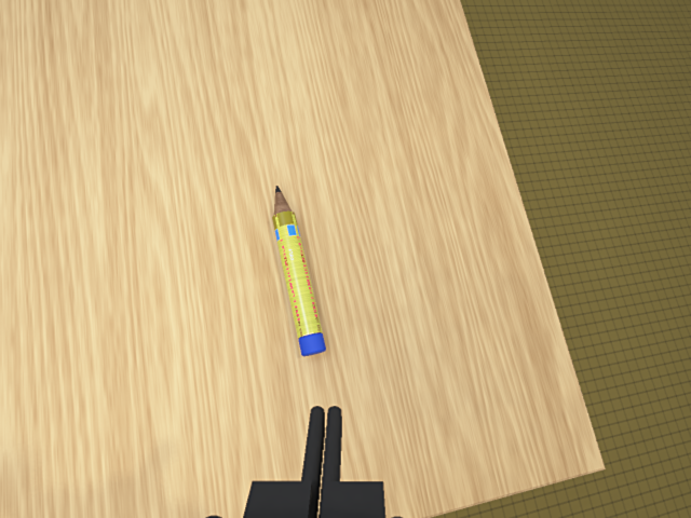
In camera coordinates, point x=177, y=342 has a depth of 36.1 cm.
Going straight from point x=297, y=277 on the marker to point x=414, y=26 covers 29.3 cm.
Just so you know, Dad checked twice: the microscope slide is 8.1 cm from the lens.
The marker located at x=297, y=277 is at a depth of 37.4 cm.
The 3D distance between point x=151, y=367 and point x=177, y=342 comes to 2.4 cm.
